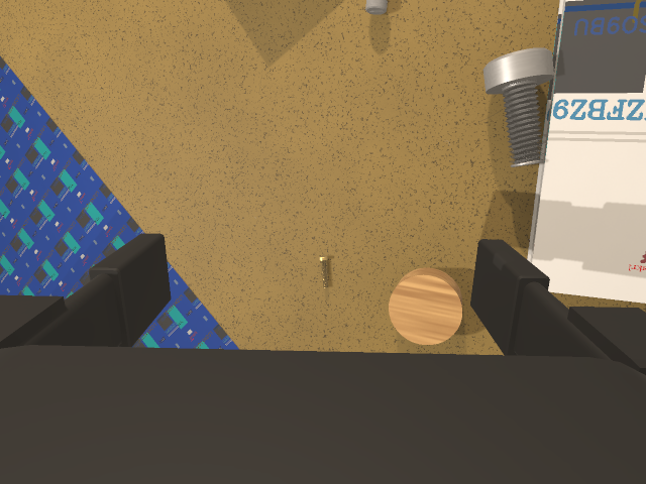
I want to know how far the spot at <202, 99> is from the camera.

279mm

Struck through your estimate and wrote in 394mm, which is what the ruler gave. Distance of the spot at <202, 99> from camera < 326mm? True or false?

false

